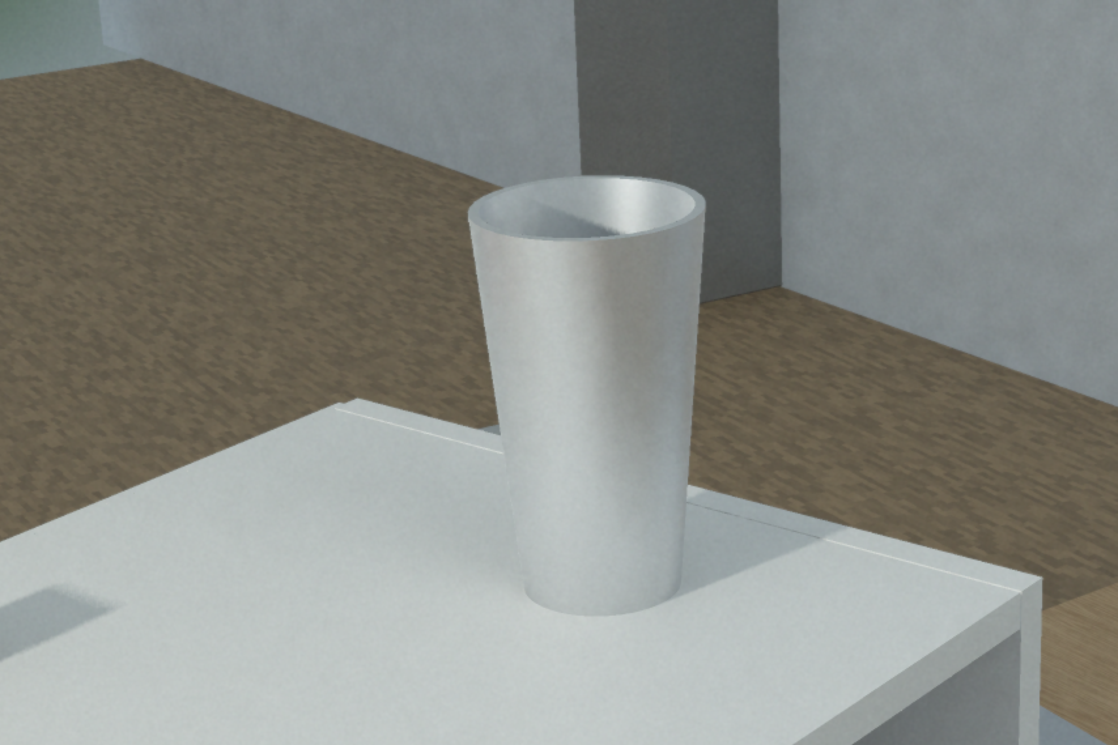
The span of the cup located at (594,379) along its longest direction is 13 cm.
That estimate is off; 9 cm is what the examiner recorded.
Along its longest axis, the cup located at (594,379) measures 9 cm.
